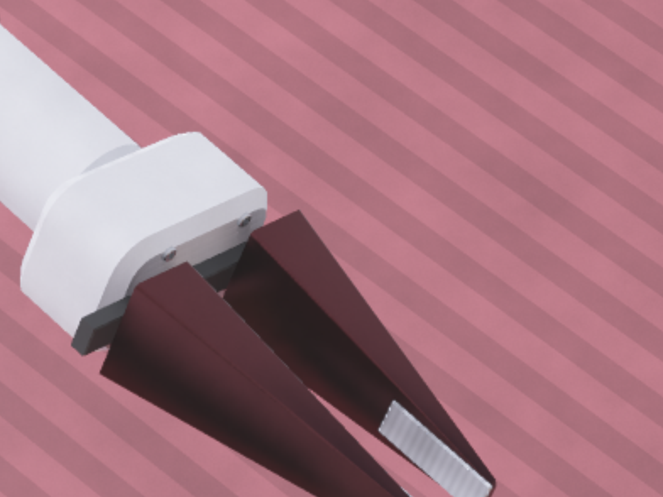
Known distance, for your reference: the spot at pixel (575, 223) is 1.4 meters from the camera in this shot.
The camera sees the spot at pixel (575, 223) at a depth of 1.4 meters.
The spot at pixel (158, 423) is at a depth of 1.342 meters.
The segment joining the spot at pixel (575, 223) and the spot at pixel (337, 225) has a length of 0.092 meters.
